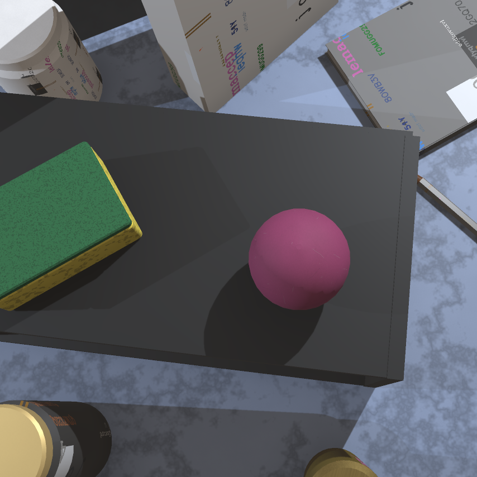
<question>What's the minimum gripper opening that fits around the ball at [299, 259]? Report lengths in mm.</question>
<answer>In reality, the ball at [299, 259] is 59mm wide.</answer>
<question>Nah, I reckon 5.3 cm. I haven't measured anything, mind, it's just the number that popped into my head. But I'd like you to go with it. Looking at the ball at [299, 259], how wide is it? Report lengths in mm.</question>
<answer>For the ball at [299, 259], the width is 59mm.</answer>
